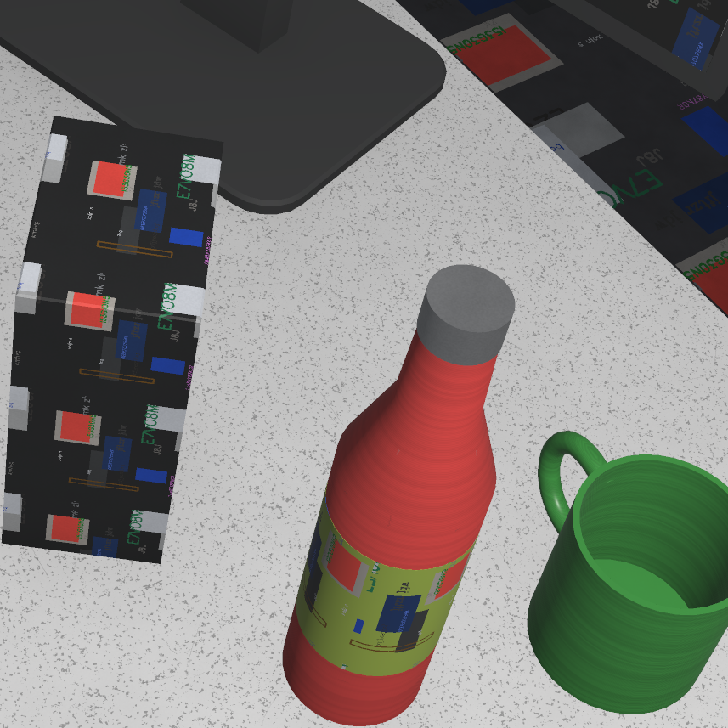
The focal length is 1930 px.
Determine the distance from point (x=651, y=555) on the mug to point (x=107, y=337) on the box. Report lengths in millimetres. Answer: Approximately 280 millimeters
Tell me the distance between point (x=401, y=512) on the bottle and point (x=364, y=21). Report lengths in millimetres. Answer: Approximately 452 millimeters
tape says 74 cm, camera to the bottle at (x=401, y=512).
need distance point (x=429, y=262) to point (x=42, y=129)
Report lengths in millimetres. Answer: Approximately 225 millimeters
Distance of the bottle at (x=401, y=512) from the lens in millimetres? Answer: 740 millimeters
